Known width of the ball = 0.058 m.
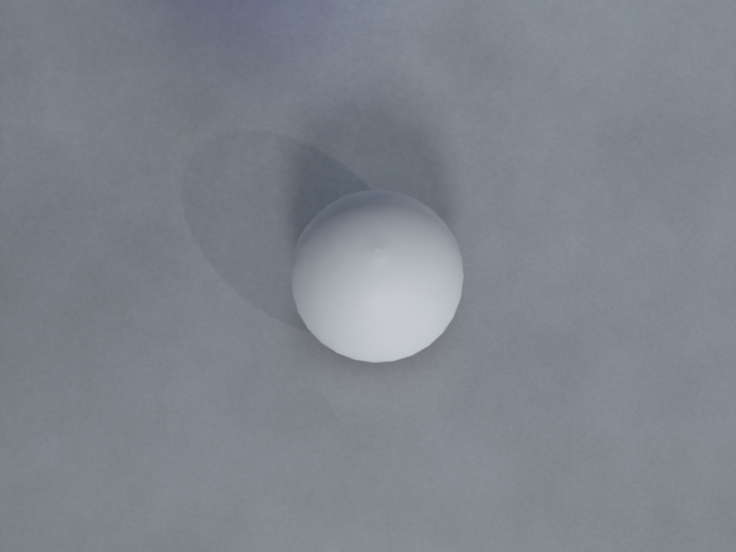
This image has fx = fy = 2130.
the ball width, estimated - 0.058 m.
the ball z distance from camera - 0.708 m.
